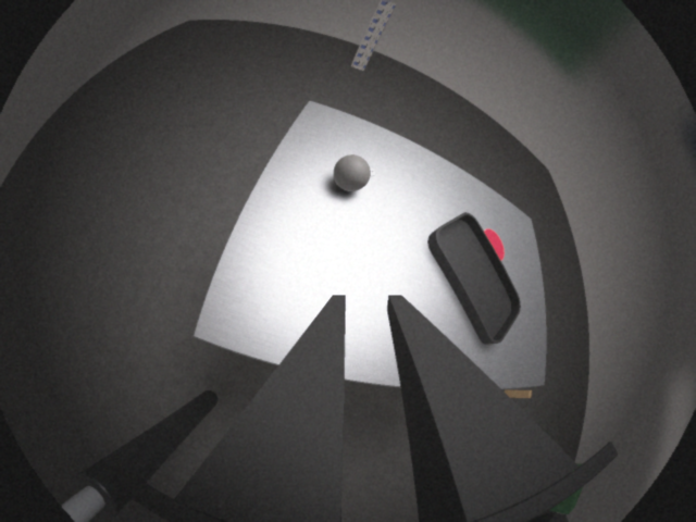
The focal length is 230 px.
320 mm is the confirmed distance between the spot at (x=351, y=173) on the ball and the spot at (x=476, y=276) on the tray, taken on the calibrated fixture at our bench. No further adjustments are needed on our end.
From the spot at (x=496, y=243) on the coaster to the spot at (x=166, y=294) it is 1428 mm.
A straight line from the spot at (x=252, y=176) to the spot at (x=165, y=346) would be 1142 mm long.
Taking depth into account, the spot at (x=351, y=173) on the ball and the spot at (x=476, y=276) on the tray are 320 mm apart.
